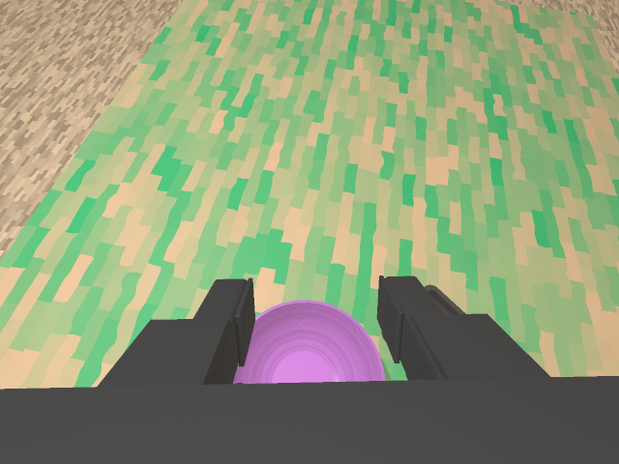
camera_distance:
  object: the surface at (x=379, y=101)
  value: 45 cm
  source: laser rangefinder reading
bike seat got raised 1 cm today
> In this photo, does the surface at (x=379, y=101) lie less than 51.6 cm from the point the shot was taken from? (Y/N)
Y
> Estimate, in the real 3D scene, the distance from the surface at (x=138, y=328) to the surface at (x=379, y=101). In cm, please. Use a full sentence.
The direct distance between the surface at (x=138, y=328) and the surface at (x=379, y=101) works out to 38.7 cm.
